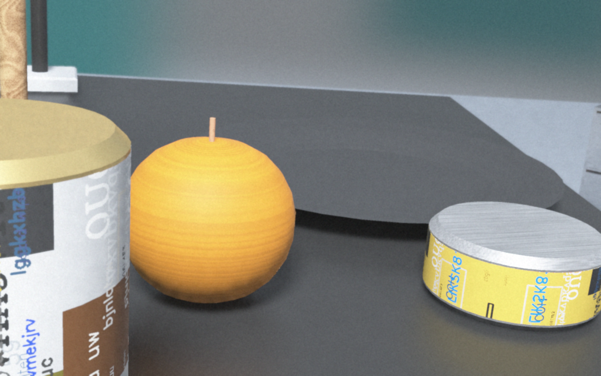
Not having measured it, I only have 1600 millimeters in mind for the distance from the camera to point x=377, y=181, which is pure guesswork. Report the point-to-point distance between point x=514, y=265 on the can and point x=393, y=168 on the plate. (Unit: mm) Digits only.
246
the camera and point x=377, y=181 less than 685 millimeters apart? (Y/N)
Y.
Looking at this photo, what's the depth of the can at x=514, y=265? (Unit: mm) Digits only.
355
